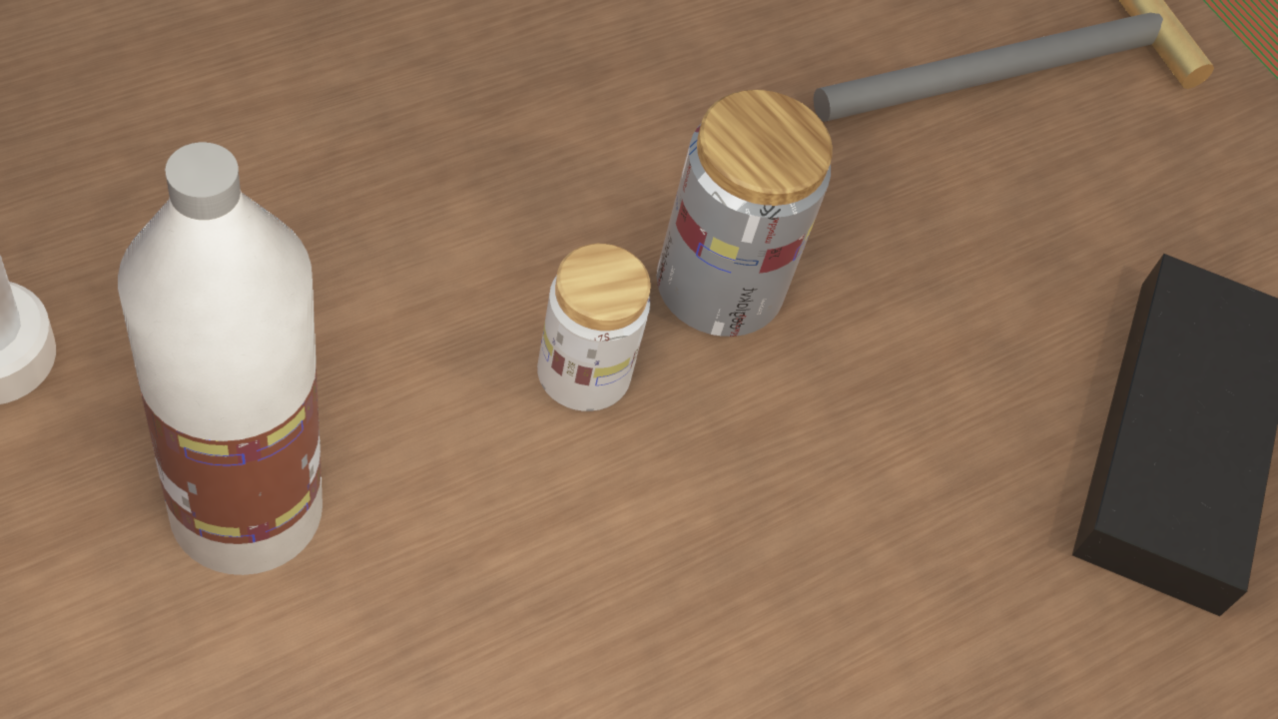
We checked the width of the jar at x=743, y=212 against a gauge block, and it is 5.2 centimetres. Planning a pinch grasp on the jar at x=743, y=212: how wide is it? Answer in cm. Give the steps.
Real size = 5.2 cm (as stated)
So the width is 5.2 cm.
